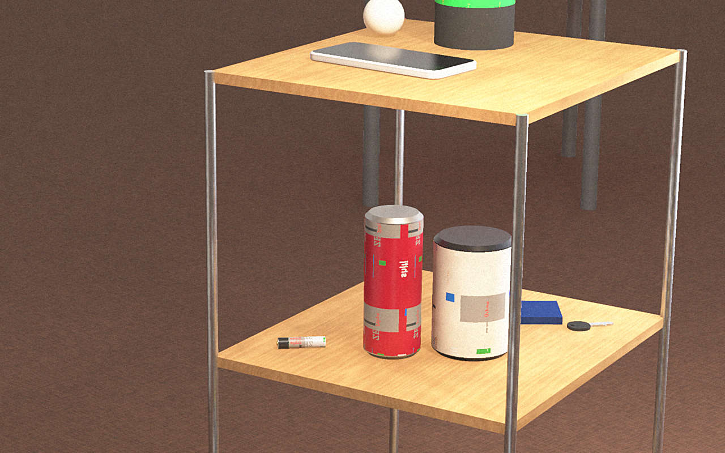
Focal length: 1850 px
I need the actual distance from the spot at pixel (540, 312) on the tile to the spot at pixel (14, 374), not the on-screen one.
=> About 0.88 m apart.
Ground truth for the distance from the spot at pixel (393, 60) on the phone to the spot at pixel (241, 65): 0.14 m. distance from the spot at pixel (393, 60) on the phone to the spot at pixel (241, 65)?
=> I'll go with the given 0.14 m.
